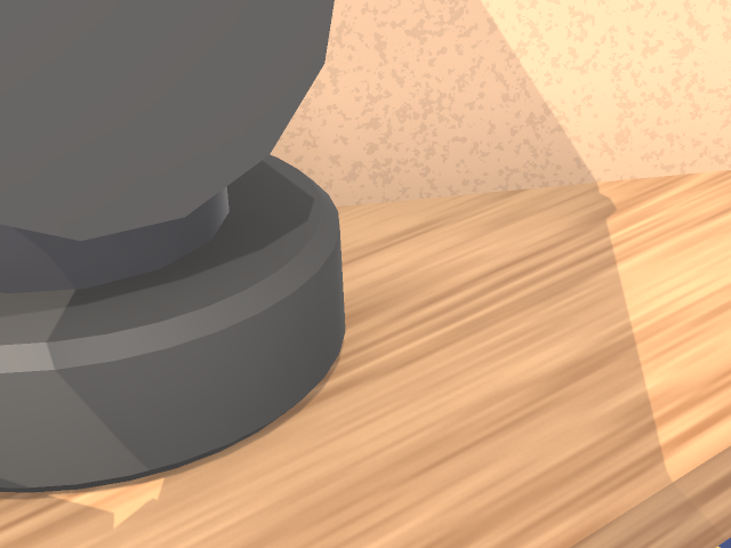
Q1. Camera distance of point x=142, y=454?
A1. 26.7 cm from the camera.

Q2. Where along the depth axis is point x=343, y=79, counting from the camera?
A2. Approximately 38.2 cm.

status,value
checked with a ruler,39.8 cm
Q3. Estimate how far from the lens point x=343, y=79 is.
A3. That's 39.8 cm.

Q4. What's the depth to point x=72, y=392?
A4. The camera is 26.8 cm from point x=72, y=392.

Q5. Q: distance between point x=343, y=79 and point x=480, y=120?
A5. I get 4.6 cm.

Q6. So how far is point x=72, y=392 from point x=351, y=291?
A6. I get 11.1 cm.

